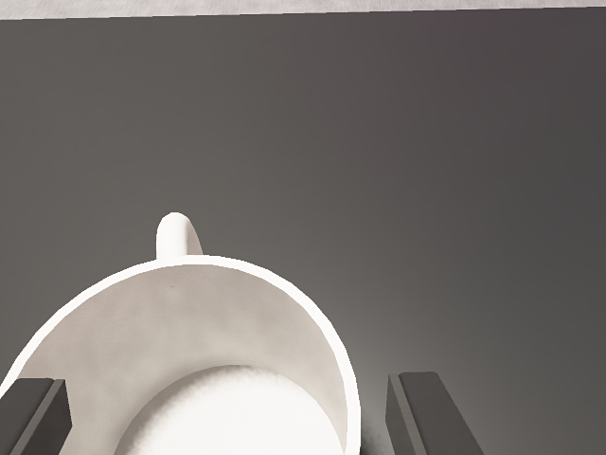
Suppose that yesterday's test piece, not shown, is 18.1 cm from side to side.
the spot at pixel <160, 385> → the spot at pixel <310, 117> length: 16.3 cm
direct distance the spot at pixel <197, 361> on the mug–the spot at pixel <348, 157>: 13 cm
